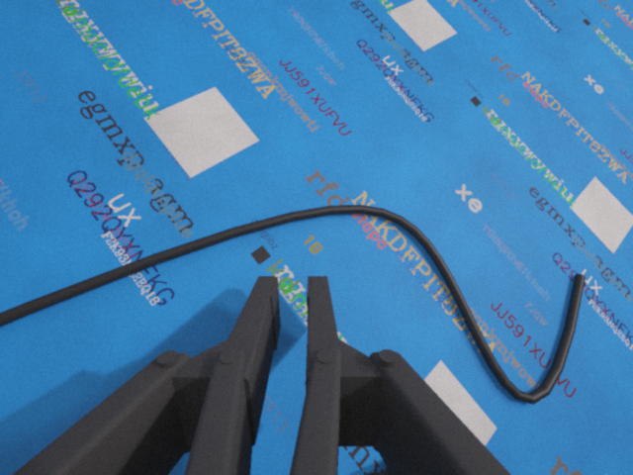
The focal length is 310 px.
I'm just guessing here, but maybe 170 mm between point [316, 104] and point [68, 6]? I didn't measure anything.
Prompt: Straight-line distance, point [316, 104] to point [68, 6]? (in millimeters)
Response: 135

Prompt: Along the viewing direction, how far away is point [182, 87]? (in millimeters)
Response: 159

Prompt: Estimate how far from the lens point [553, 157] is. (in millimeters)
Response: 208

